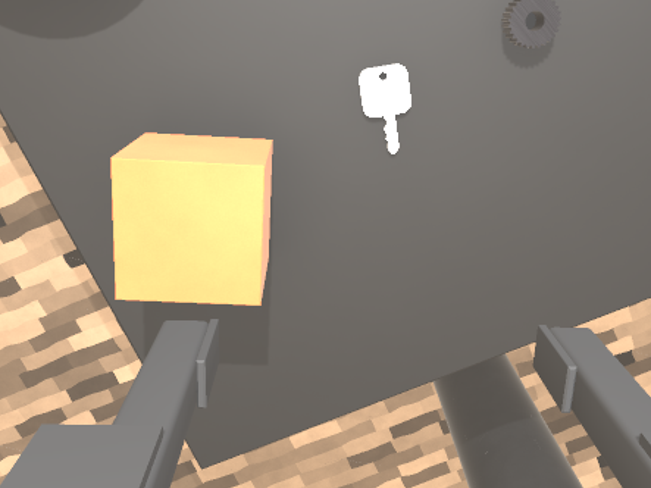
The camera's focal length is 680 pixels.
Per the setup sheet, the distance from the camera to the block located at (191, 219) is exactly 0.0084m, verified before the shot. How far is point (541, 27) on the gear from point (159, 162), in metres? 0.184m
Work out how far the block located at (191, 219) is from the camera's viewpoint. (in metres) Roughly 0.283m. The 0.0084m figure must have the wrong number or unit.
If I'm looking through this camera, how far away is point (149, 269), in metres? 0.29m
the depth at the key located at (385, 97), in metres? 0.327m
